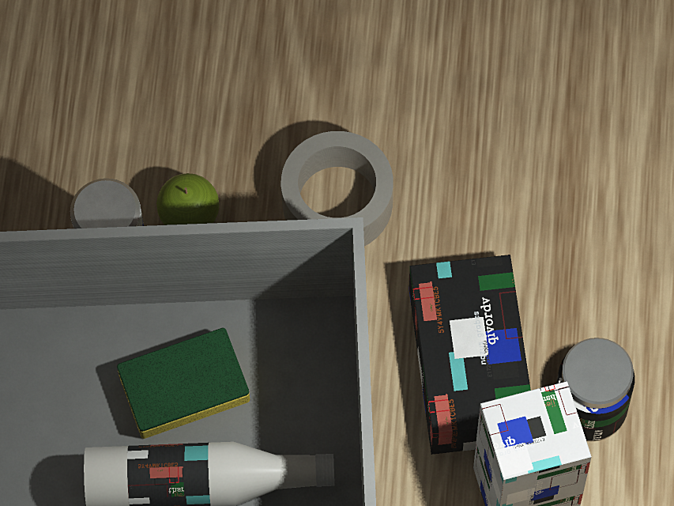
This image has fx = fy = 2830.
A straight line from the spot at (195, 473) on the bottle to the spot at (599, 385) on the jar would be 0.38 m long.
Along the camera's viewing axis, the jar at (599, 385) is 2.61 m out.
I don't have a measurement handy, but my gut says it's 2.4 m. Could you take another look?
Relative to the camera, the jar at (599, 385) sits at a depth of 2.61 m.
